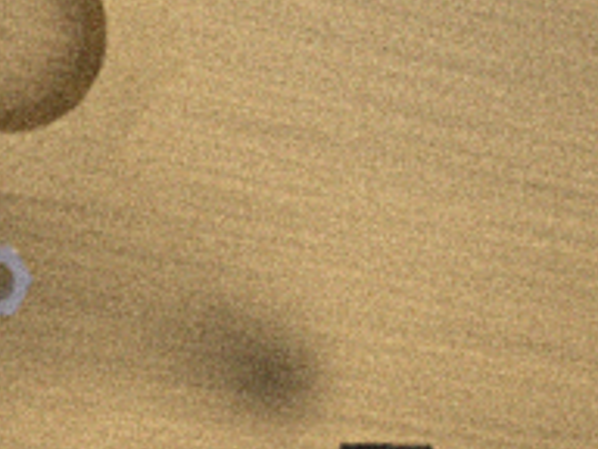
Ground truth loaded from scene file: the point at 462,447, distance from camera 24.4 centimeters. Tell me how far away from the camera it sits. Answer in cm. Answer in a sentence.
In camera coordinates, the point at 462,447 has a depth of 24.4 centimeters.
